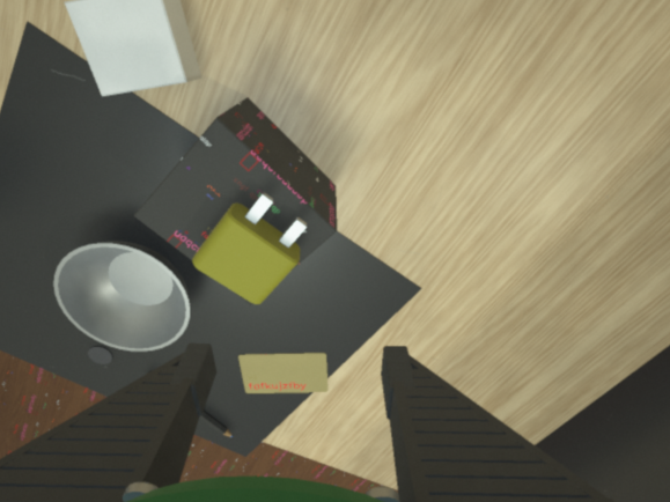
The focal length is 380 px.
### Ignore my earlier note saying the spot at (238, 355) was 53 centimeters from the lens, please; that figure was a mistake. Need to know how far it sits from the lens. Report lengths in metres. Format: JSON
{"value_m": 0.369}

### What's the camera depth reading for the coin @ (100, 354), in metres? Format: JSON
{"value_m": 0.366}

